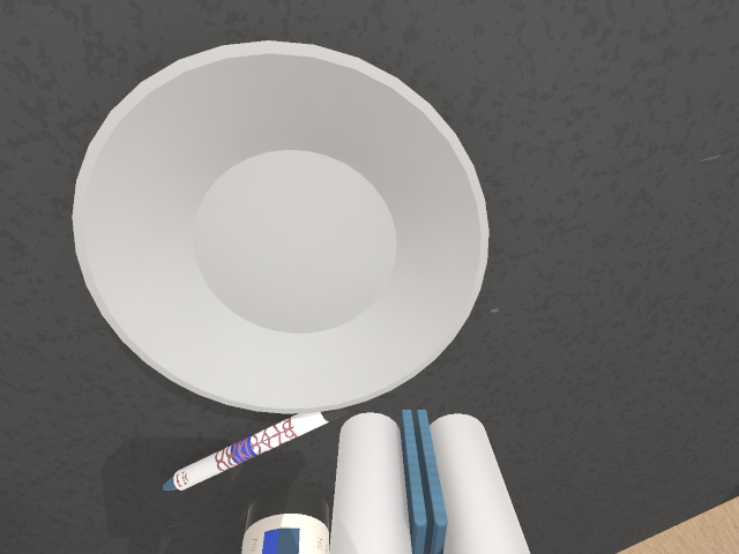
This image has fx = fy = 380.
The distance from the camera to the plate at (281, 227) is 14.6 cm.
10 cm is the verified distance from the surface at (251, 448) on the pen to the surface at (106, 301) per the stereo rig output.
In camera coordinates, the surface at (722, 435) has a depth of 24 cm.
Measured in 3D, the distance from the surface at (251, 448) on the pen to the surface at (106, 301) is 10 cm.
